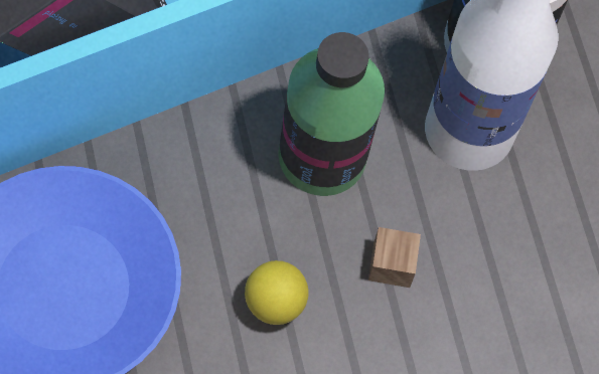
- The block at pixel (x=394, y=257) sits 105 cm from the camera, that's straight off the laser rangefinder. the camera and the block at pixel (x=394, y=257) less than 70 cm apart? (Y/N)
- N
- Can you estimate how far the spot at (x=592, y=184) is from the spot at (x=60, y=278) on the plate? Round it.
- 35 cm
